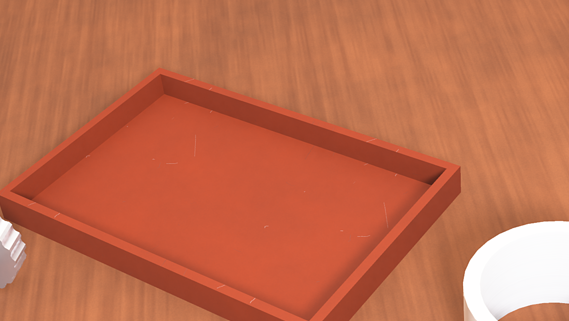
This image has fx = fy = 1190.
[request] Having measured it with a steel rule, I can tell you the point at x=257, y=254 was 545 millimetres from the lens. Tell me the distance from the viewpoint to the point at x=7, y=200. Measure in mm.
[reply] Approx. 577 millimetres
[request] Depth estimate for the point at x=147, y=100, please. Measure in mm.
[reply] Approx. 648 millimetres
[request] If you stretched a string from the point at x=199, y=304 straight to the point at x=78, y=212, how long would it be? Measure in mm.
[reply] Approx. 95 millimetres
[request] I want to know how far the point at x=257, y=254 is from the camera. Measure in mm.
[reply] 545 millimetres
